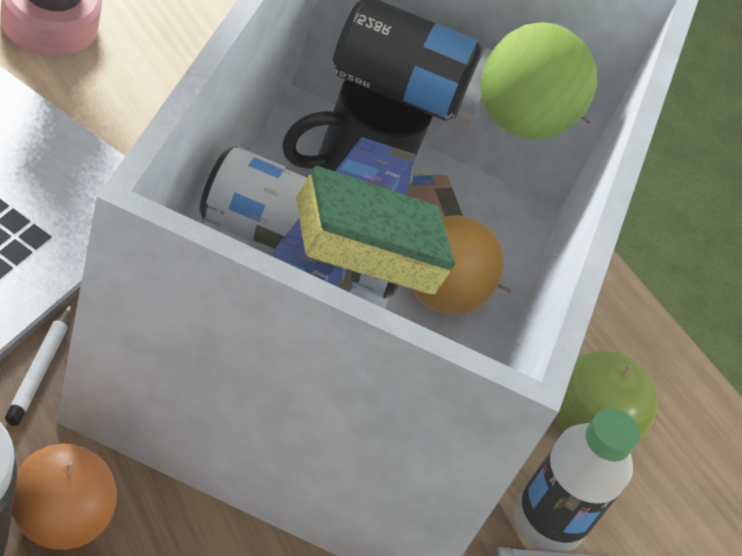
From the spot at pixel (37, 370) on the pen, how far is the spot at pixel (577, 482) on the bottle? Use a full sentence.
The direct distance between the spot at pixel (37, 370) on the pen and the spot at pixel (577, 482) on the bottle works out to 34.5 centimetres.
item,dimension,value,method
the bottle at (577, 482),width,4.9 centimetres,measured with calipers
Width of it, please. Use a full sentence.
Width-wise, the bottle at (577, 482) comes in at 4.9 centimetres.
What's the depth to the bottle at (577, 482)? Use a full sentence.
The bottle at (577, 482) sits 88.8 centimetres from the camera.
